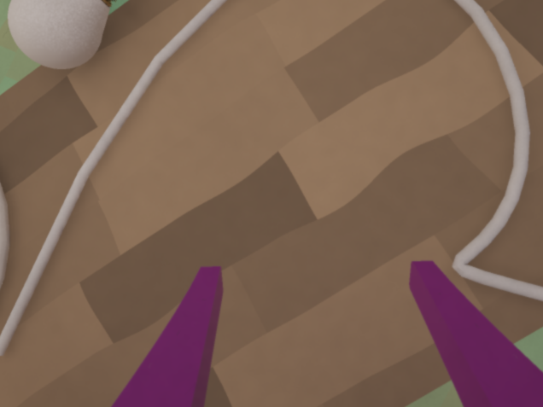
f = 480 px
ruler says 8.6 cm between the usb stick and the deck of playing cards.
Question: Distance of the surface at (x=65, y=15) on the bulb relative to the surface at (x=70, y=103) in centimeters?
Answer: 4.1 centimeters

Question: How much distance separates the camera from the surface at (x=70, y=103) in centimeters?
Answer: 21.3 centimeters

